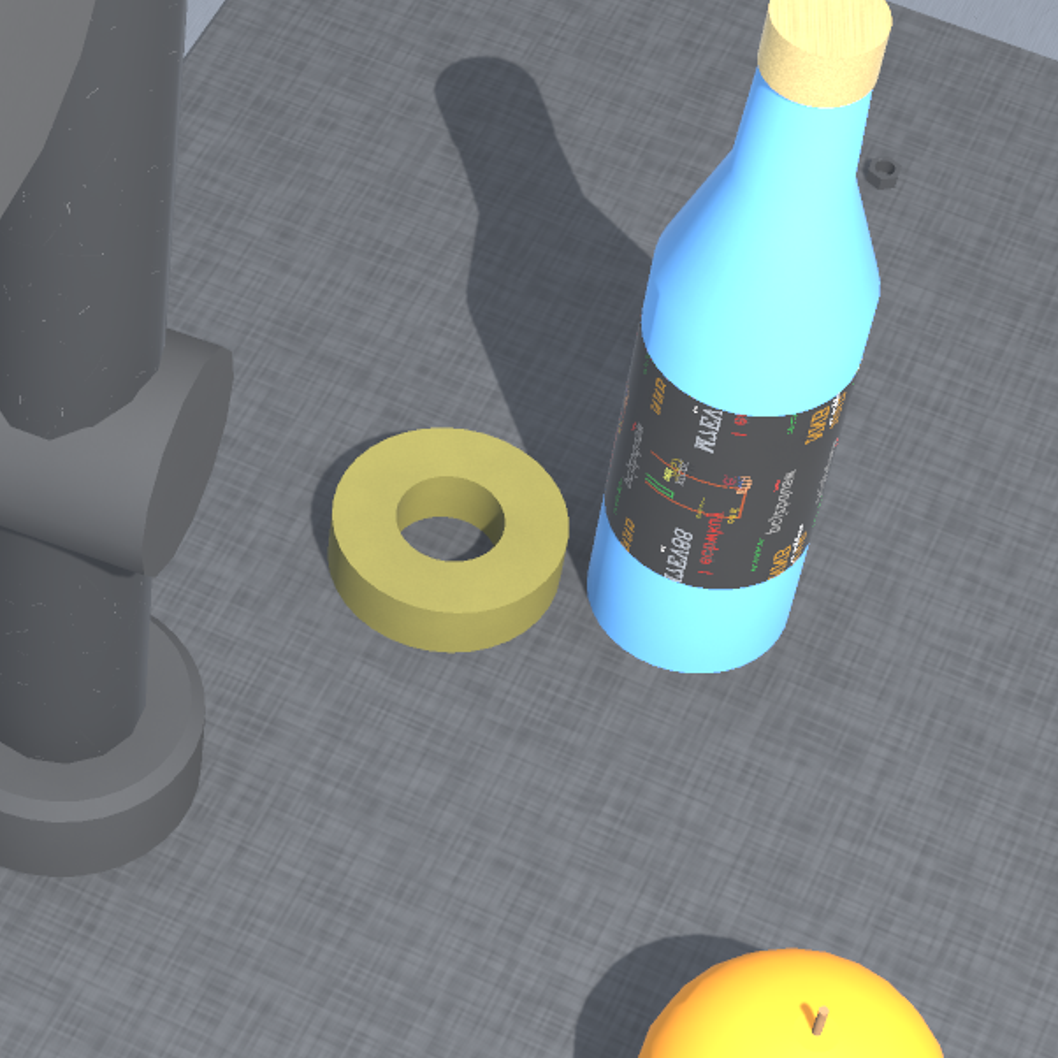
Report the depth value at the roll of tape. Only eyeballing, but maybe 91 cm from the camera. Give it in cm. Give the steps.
True size ≈ 6.8 cm
Opposite edges: (331, 518), (563, 561)
Size in the image = √((563 - 331)² + (561 - 518)²) = 236 px
Focal length ≈ 3640 px
Distance = focal length × true size / size in the image = 3640 × 6.8 / 236 = 104.9 cm
